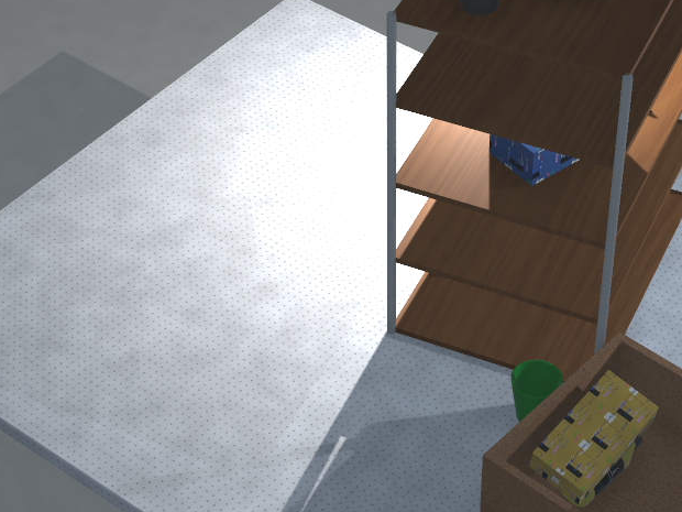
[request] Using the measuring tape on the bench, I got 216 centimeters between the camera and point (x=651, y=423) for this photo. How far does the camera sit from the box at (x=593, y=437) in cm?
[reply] Approximately 205 centimeters.
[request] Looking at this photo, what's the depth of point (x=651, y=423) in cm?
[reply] 216 centimeters.
